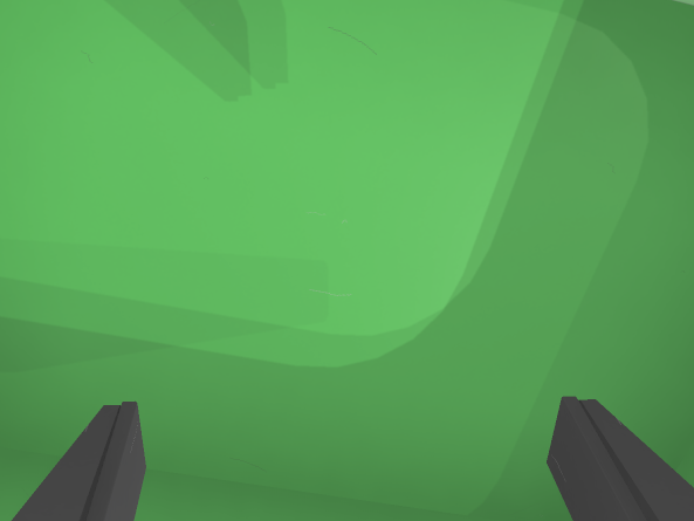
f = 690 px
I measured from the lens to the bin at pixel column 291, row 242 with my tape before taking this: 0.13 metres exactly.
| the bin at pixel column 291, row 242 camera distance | 0.13 metres. |
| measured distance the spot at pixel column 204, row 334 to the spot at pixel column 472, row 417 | 0.06 metres. |
